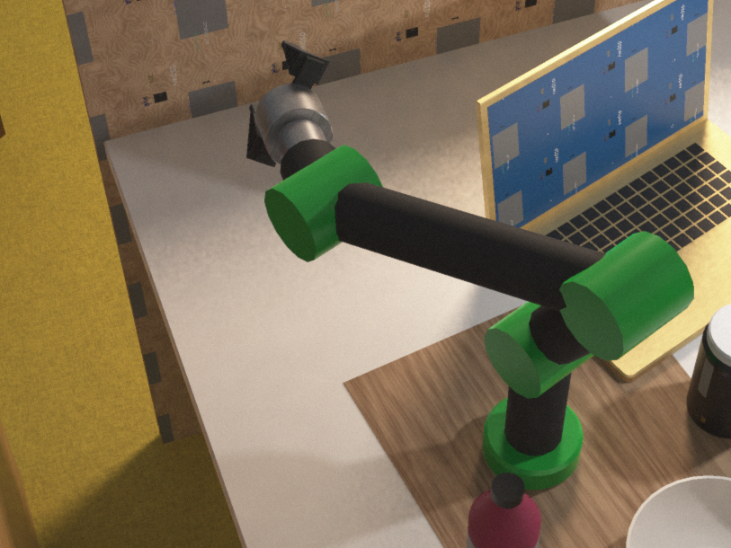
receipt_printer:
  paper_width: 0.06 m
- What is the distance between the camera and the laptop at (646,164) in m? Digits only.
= 1.86
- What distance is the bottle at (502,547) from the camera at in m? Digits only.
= 1.4
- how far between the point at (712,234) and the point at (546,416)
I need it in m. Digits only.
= 0.4
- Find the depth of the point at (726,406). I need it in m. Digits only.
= 1.58
